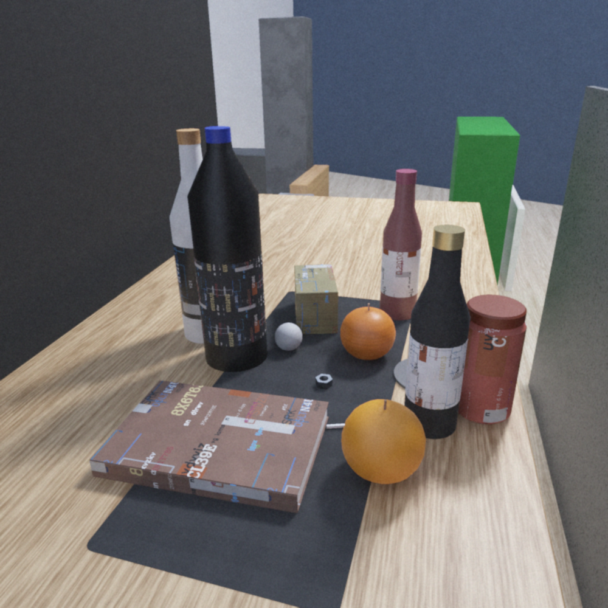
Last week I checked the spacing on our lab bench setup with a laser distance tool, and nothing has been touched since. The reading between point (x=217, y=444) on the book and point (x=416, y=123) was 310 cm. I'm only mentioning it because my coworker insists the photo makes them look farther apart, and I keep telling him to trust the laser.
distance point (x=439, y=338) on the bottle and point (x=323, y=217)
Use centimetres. 66.9
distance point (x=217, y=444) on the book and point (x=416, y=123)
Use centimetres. 310
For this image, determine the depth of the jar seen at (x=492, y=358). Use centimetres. 40.7
